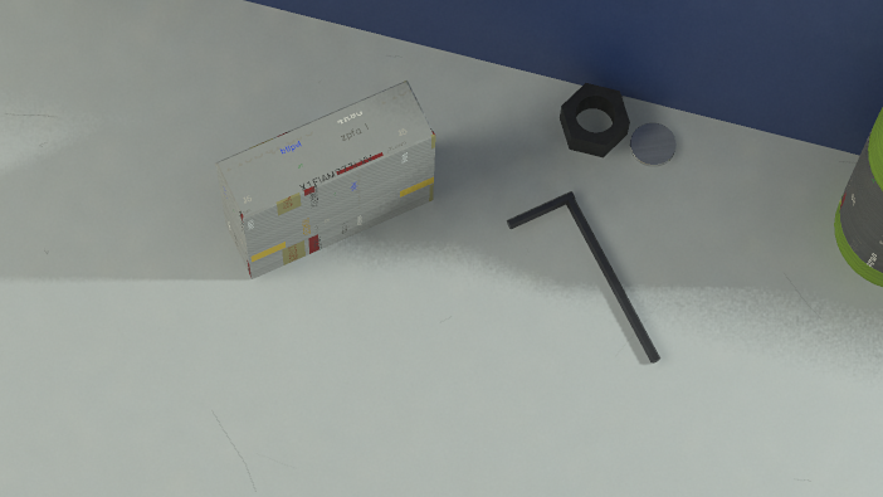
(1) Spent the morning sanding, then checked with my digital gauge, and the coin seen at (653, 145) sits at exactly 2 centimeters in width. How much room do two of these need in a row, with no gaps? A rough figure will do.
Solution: 4 centimeters
